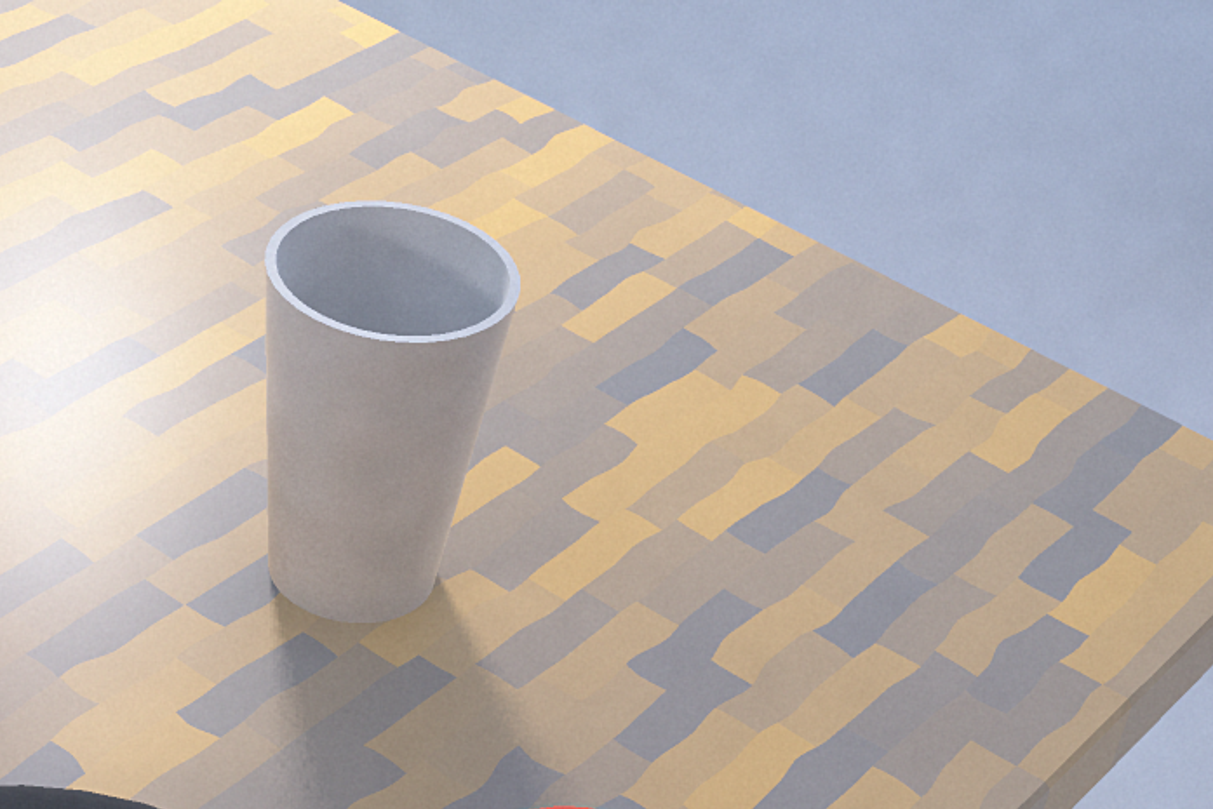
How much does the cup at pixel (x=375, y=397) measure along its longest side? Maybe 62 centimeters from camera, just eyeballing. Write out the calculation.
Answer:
Distance: about 85.0 cm
Opposite edges: (392, 202), (392, 618)
Size in the image = 618 - 202 = 416 px
Focal length: about 2900 px
Real size = distance * size in the image / focal length = 85.0 * 416 / 2900 = 12.2 cm
